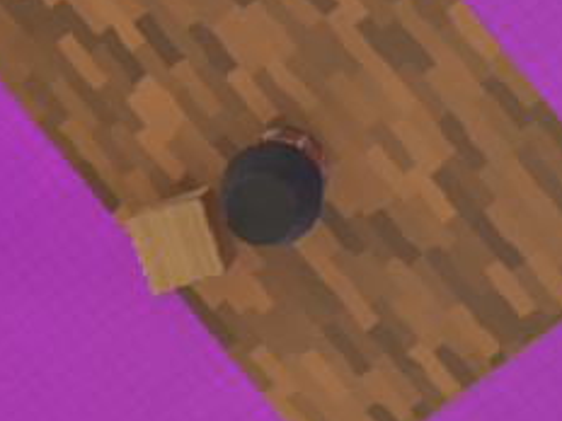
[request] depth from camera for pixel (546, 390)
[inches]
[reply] Relative to the camera, pixel (546, 390) sits at a depth of 19.3 inches.
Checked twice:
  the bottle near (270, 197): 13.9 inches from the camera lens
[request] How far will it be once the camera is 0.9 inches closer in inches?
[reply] Going by the figure you gave, it's 13 inches.
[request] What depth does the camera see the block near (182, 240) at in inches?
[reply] The z-distance from the camera to the block near (182, 240) is 18.3 inches.
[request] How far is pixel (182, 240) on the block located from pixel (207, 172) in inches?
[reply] Between pixel (182, 240) on the block and pixel (207, 172), the distance is 2.3 inches.
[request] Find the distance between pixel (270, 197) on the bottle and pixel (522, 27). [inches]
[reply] Pixel (270, 197) on the bottle and pixel (522, 27) are 8.6 inches apart.
